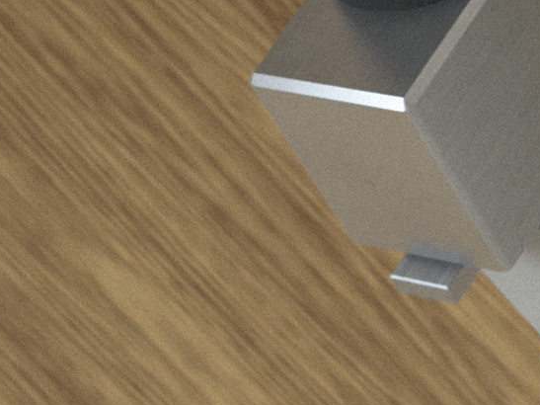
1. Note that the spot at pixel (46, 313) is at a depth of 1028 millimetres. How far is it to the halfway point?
It works out to 514 millimetres.
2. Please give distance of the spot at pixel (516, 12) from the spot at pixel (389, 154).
It comes to 34 millimetres.
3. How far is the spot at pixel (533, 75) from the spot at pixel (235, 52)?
Straight line: 373 millimetres.
